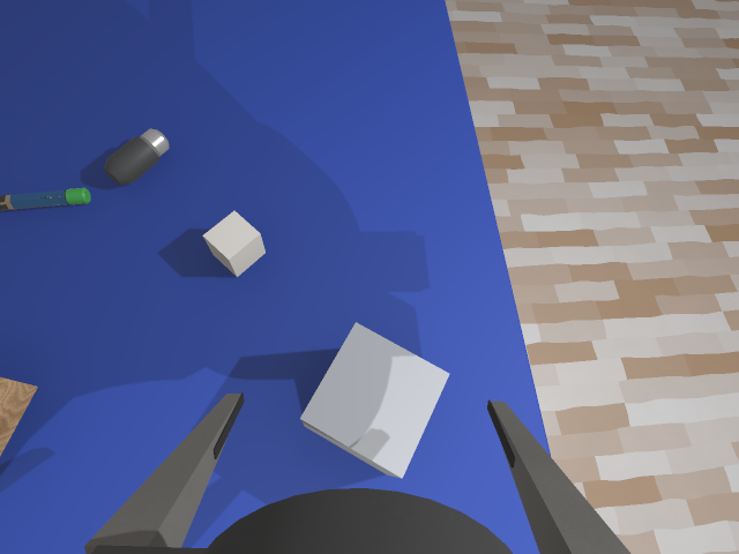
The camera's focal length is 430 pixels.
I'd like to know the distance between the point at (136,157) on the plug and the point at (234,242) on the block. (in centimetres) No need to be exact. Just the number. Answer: 10
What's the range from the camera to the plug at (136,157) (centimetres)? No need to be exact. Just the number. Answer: 29
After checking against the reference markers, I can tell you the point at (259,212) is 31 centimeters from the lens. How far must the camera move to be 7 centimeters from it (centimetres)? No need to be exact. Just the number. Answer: 24
